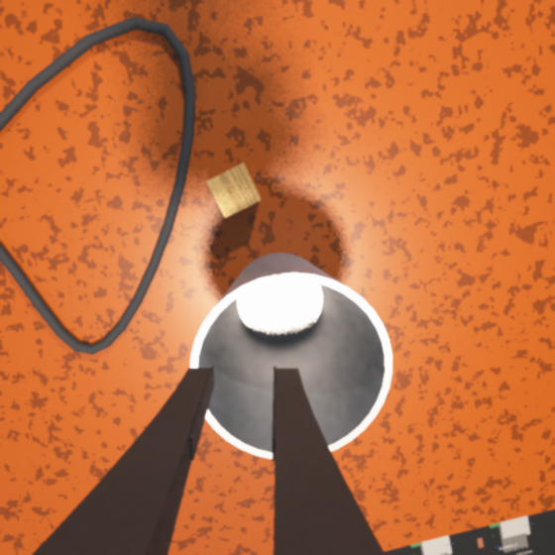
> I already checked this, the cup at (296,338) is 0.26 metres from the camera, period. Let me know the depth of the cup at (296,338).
0.26 metres
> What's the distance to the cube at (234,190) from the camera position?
roughly 0.226 metres
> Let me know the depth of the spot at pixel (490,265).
roughly 0.26 metres
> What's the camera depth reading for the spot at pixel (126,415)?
roughly 0.272 metres
